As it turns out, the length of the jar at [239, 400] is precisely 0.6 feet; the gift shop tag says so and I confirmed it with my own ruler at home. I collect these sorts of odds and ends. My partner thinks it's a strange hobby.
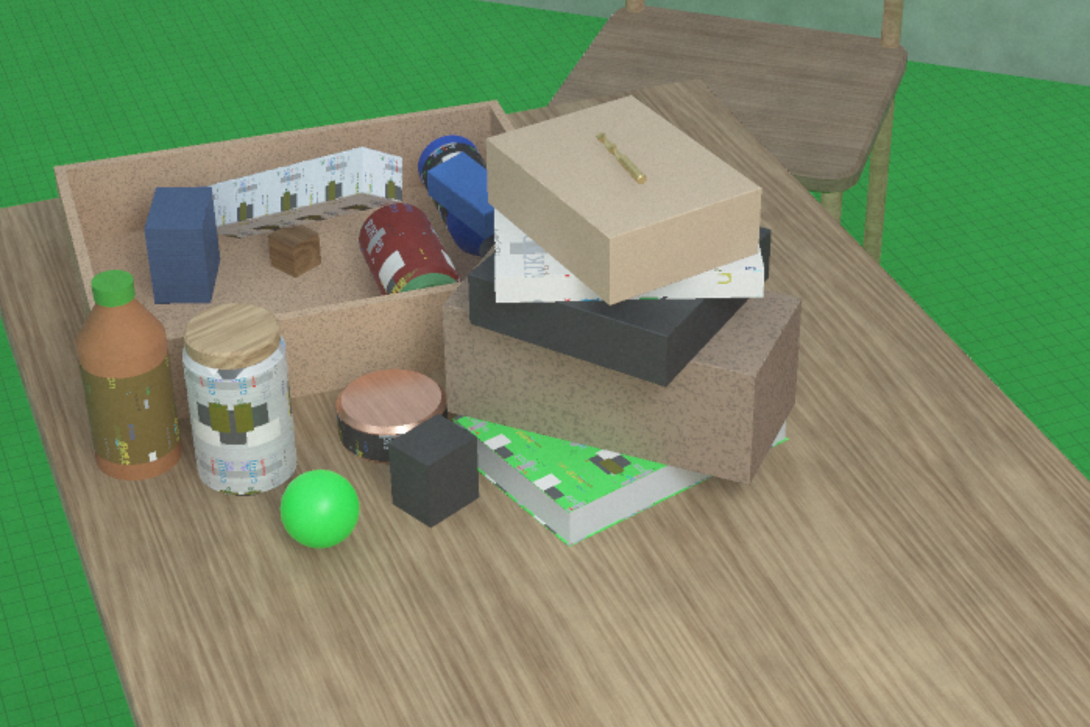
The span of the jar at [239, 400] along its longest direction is 0.6 feet.
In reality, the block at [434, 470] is 0.3 feet wide.
